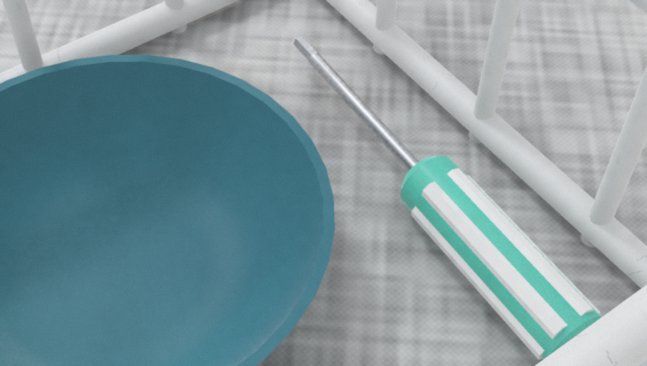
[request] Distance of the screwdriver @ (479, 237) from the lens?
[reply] 0.27 m.
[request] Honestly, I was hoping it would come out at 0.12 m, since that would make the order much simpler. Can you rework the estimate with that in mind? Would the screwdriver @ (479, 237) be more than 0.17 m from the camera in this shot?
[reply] Yes.
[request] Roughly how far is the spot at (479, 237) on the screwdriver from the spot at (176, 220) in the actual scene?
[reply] 0.09 m.
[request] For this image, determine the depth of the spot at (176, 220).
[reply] 0.29 m.
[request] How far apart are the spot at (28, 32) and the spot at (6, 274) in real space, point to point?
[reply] 0.08 m.
